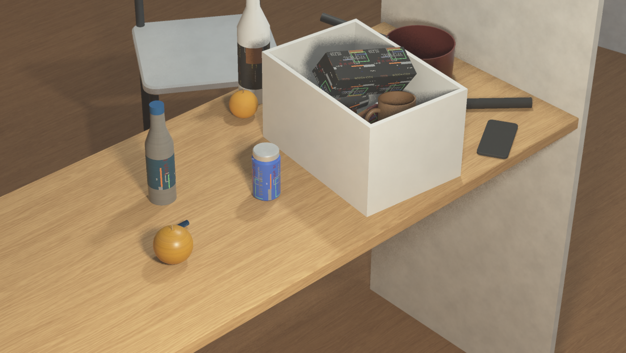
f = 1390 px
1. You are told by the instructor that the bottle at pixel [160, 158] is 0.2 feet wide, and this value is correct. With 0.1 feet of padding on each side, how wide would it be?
0.4 feet
